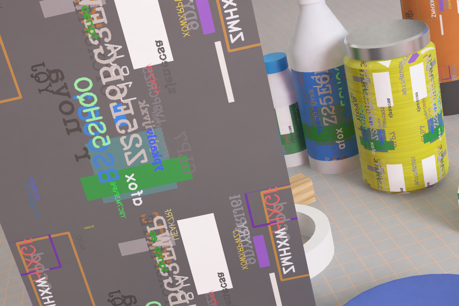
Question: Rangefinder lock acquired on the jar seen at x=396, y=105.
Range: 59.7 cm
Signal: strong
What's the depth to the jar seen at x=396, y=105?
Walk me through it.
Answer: Depth ≈ 59.7 cm (from the question)
Answer: 59.7 cm
